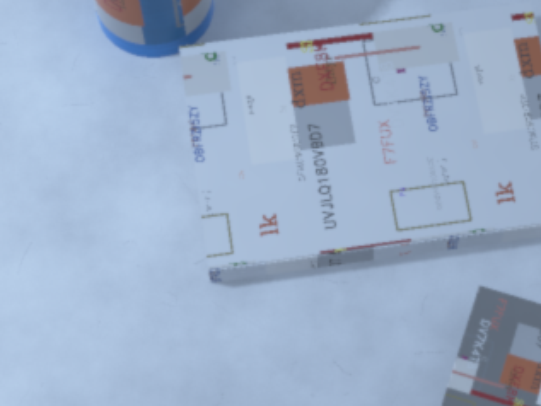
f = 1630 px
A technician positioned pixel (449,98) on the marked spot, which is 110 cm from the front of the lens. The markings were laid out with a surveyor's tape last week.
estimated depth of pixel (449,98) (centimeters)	110
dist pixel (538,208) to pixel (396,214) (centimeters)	9
